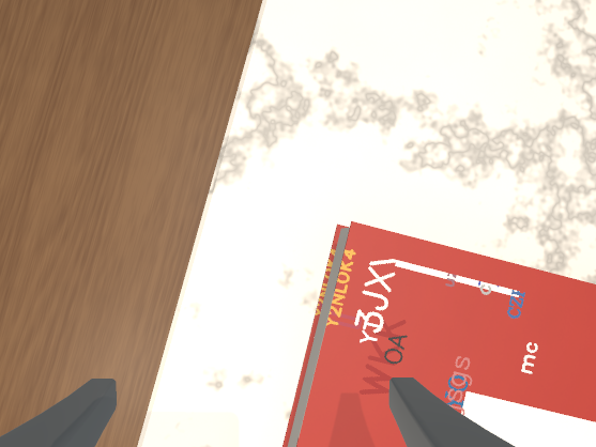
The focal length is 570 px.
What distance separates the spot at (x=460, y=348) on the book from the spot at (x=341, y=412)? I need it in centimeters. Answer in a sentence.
It's about 5.2 cm.
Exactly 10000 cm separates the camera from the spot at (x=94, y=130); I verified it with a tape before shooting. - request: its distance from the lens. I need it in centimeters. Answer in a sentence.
Roughly 105.5 cm. The 10000 cm figure must have the wrong number or unit.
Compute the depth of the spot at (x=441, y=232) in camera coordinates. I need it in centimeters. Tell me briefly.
About 25.1 cm from the camera.
